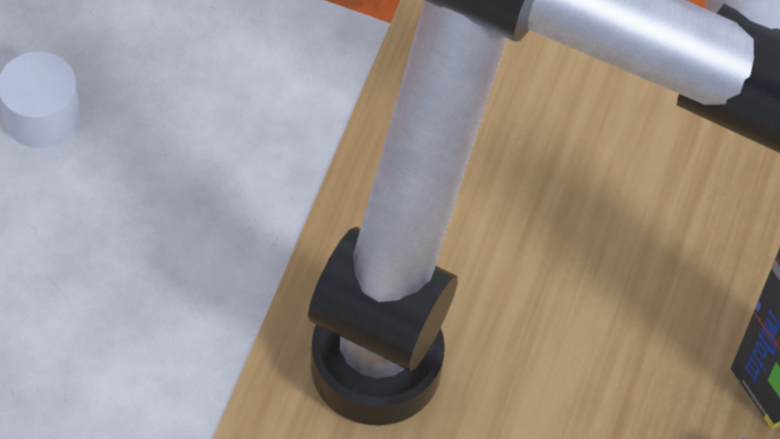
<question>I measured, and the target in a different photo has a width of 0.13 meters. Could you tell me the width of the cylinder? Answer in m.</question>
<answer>0.05</answer>
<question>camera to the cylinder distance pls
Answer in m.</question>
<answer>1.46</answer>
